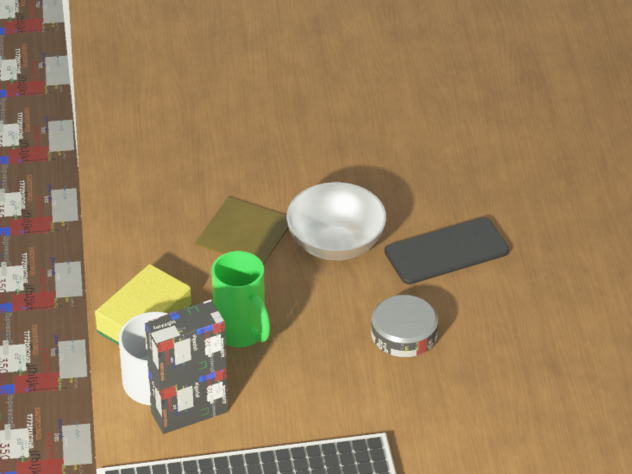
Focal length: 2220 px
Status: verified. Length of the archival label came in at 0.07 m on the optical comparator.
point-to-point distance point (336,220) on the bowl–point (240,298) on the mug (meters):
0.27
